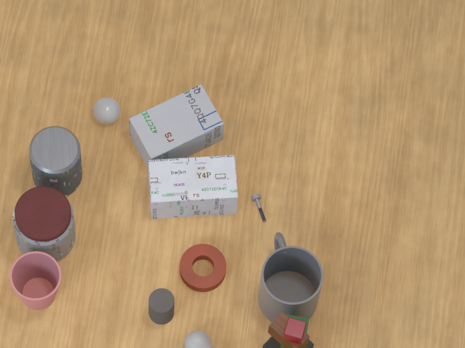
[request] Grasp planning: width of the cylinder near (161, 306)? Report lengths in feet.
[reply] 0.1 ft
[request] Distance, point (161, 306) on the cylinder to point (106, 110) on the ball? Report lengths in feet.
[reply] 1.1 ft
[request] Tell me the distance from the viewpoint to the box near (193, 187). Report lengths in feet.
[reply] 10.6 ft
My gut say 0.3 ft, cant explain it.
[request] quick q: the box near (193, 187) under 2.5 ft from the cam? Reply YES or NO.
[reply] NO
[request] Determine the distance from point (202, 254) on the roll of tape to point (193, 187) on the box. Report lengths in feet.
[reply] 0.3 ft
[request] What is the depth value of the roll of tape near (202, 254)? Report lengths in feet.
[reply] 10.7 ft
